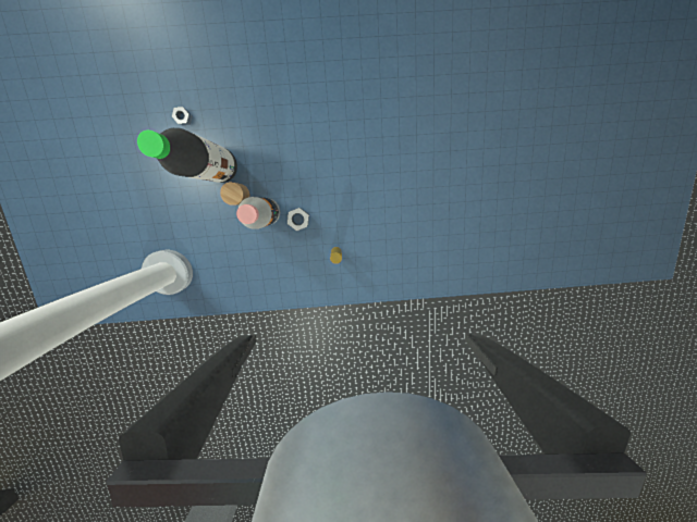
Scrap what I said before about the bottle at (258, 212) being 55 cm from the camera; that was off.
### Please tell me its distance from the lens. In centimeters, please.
approx. 41.8 cm

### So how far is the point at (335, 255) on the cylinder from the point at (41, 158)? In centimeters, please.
approx. 57.3 cm

